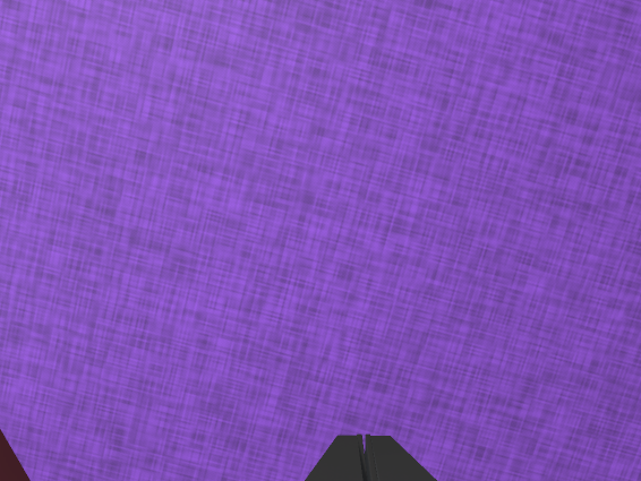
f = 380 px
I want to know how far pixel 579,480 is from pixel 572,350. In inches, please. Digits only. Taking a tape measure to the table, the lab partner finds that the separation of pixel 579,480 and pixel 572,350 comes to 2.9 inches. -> 2.9
